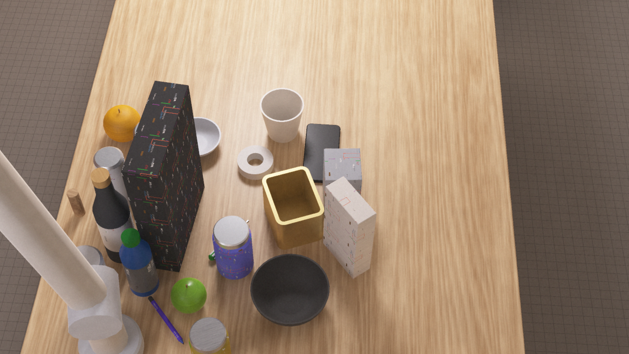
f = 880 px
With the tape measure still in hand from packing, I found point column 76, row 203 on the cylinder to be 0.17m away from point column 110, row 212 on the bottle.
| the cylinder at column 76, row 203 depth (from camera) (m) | 1.6 |
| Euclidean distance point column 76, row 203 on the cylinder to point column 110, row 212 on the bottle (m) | 0.17 |
